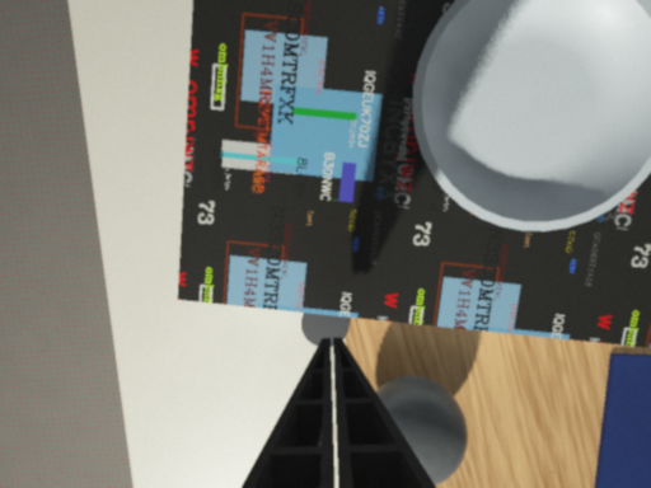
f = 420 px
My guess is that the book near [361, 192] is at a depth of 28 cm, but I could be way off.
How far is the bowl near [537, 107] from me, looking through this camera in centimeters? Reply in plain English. The distance from the camera to the bowl near [537, 107] is 14.4 centimeters.
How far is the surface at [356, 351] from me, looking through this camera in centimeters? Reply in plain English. Seen from the camera, the surface at [356, 351] lies at a depth of 19.4 centimeters.
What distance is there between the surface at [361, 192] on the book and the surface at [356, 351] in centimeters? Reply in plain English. The distance from the surface at [361, 192] on the book to the surface at [356, 351] is 8 centimeters.
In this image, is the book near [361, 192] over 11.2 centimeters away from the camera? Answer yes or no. Yes.
